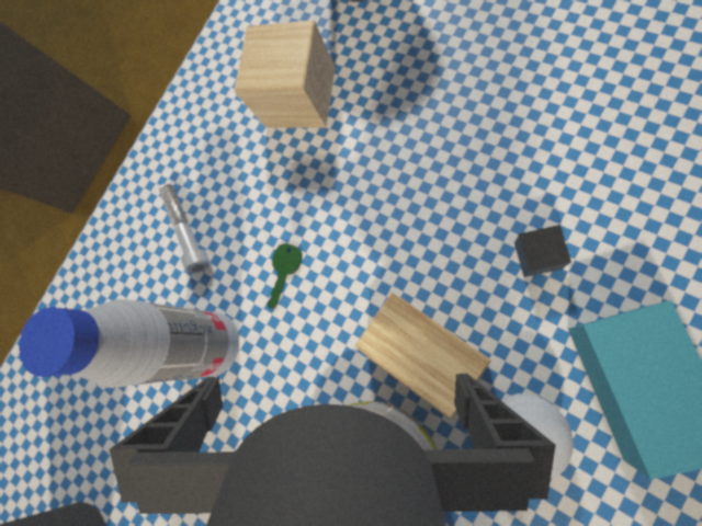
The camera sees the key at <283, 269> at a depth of 29.3 centimeters.
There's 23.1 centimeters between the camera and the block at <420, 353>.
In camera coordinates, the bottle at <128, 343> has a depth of 20.4 centimeters.
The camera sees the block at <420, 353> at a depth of 23.1 centimeters.
